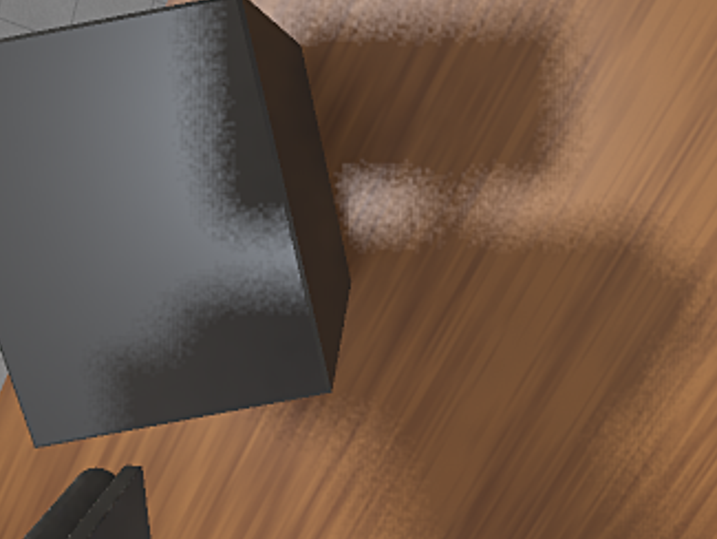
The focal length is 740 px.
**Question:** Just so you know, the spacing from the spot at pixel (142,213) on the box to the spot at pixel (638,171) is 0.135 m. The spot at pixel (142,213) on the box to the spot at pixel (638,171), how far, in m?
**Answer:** 0.135 m

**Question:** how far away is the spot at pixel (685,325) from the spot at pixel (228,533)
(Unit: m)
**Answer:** 0.147 m

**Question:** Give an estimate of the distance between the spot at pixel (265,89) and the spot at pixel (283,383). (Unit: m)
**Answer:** 0.046 m

